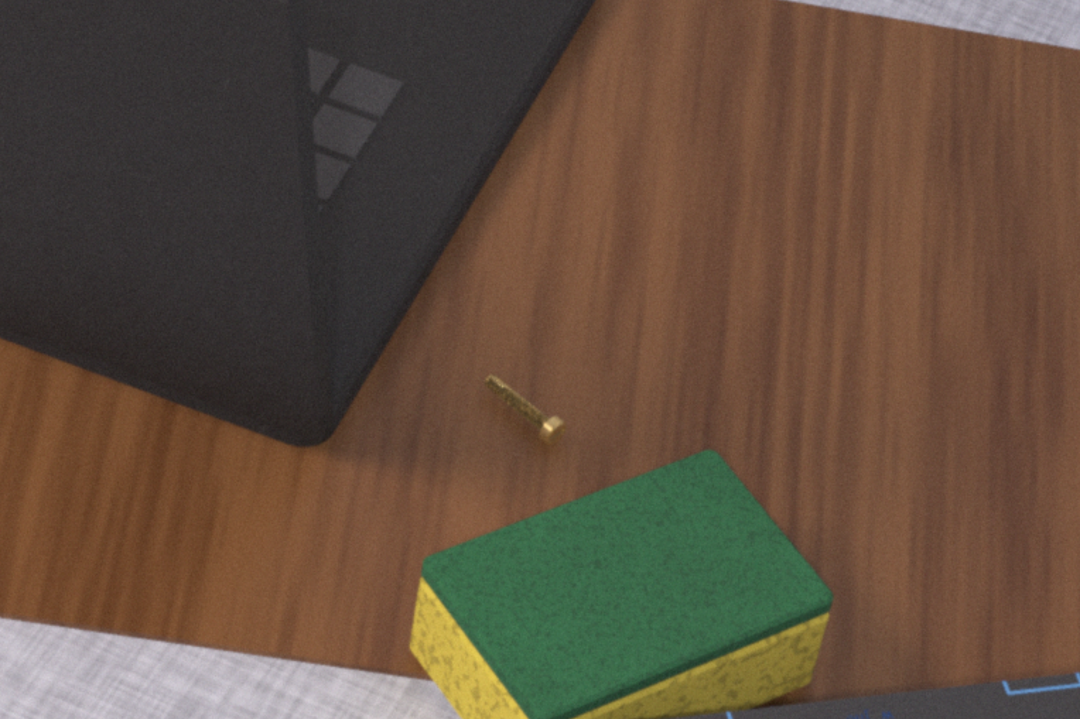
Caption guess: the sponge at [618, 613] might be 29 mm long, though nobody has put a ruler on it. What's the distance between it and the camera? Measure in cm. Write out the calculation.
Physical size ≈ 9.4 cm
Edges: (444, 693), (793, 545)
Size in the image = √((793 − 444)² + (693 − 545)²) = 379 px
Focal length ≈ 3860 px
Distance = focal length × physical size ÷ size in the image = 3860 × 9.4 ÷ 379 = 95.7 cm
